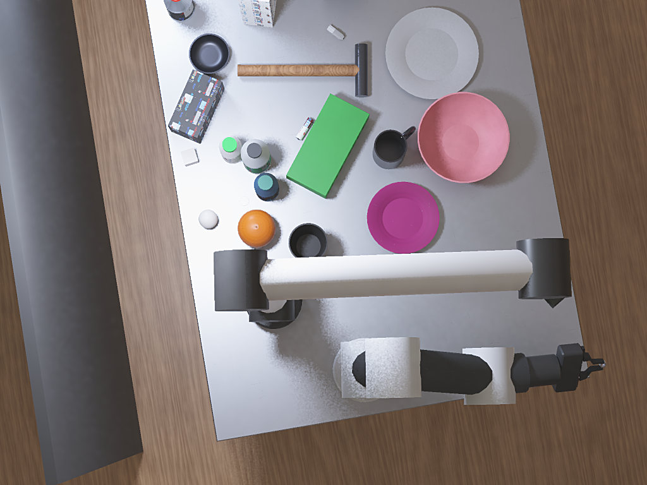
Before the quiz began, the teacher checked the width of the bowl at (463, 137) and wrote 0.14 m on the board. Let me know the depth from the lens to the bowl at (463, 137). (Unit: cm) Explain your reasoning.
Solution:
Actual size ~ 14.0 cm (from the question)
Edge pixels: (417, 137), (508, 137)
Size in the image = 508 - 417 = 91 px
Focal length ~ 1520 px
Distance from the camera = focal length * actual size / size in the image = 1520 * 14.0 / 91 = 233.8 cm
